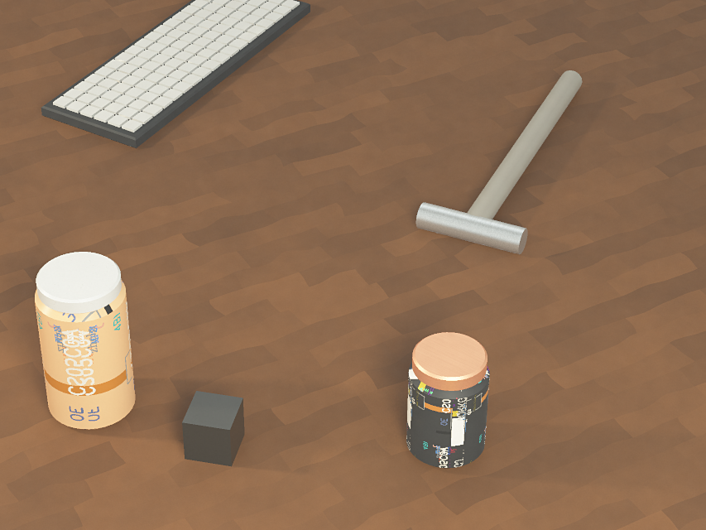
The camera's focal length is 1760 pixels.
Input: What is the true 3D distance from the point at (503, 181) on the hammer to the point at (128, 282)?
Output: Approx. 0.4 m.
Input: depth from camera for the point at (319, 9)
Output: Approx. 2.17 m.
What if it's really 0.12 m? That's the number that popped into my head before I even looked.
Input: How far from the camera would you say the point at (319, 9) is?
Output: Approx. 2.17 m.
